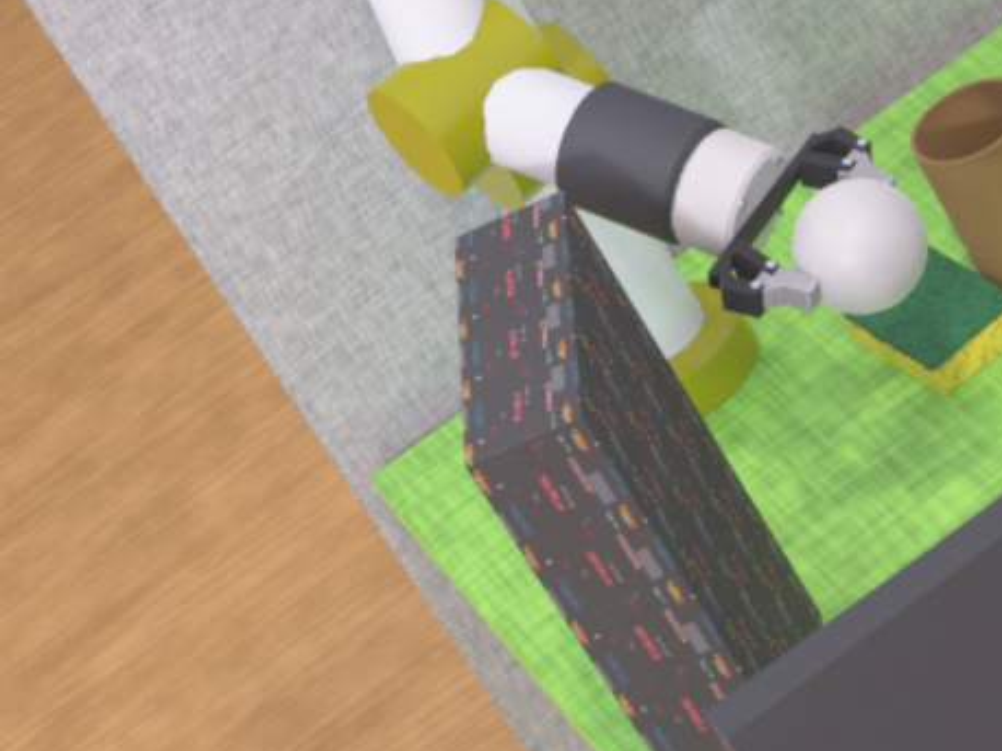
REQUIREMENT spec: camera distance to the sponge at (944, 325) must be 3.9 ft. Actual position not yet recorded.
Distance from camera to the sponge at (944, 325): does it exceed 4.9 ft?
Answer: Yes.
